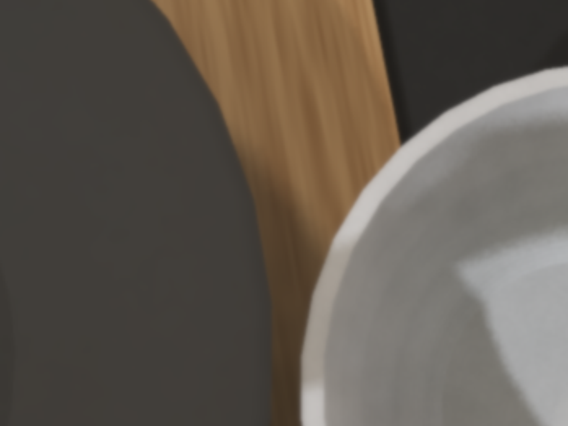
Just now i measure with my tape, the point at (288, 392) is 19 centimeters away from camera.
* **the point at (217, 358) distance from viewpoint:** 17 centimeters
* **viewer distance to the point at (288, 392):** 19 centimeters
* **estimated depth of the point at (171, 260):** 17.8 centimeters
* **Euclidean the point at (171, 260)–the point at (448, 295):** 4.6 centimeters
